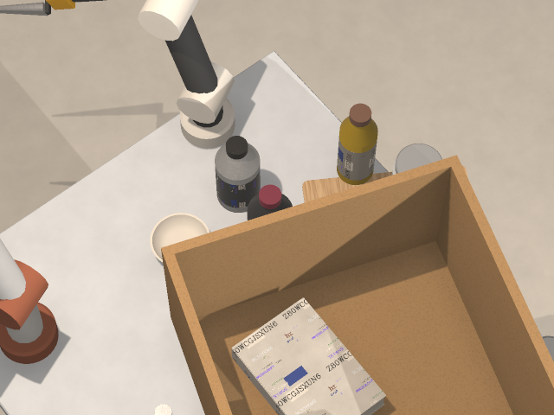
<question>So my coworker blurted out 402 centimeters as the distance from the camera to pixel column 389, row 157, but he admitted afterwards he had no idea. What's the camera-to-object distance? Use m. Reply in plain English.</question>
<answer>3.29 metres or so.</answer>
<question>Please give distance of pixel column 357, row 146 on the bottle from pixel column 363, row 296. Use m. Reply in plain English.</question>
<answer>I get 0.21 metres.</answer>
